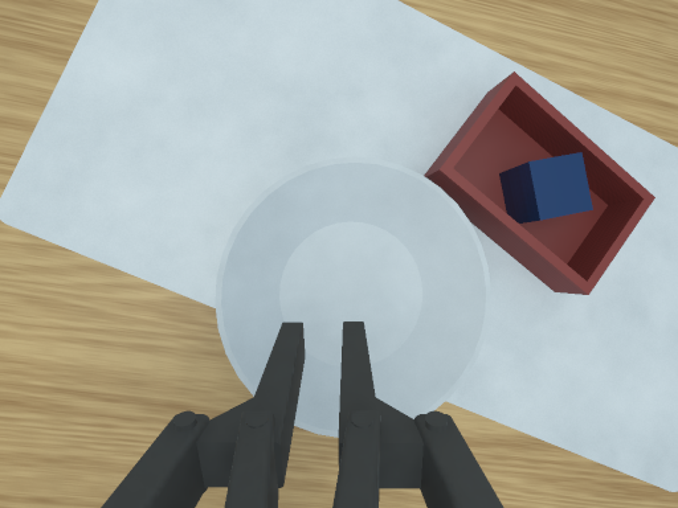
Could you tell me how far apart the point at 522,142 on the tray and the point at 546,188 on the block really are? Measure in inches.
Roughly 1.9 inches.
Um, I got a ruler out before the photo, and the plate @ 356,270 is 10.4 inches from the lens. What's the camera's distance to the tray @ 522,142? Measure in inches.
11.2 inches.
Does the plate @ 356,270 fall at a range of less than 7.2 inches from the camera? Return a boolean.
false
